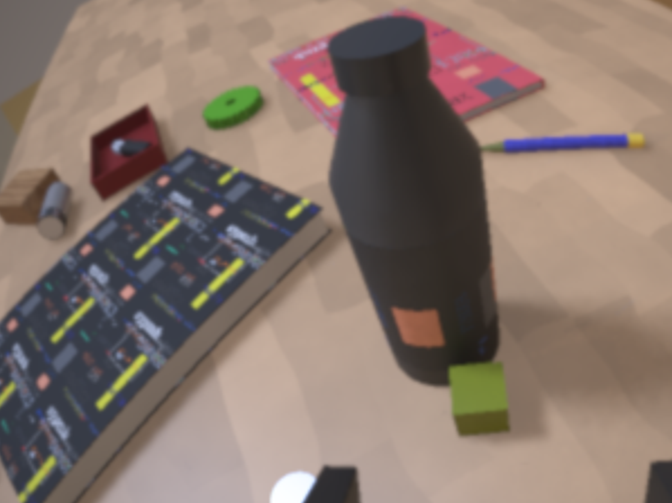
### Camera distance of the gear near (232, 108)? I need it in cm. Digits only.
47.5

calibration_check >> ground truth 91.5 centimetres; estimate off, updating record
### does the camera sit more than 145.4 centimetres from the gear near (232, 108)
nope

